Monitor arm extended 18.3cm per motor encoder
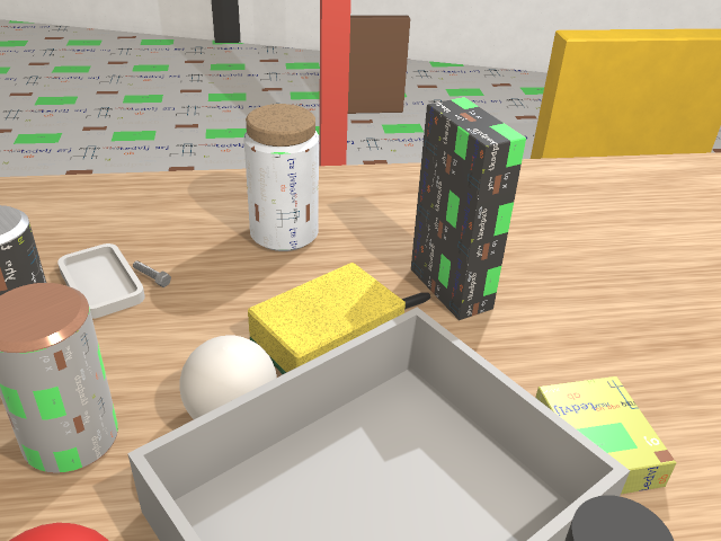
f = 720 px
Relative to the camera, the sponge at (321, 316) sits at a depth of 58.6cm.
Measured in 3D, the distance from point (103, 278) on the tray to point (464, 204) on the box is 34.2cm.
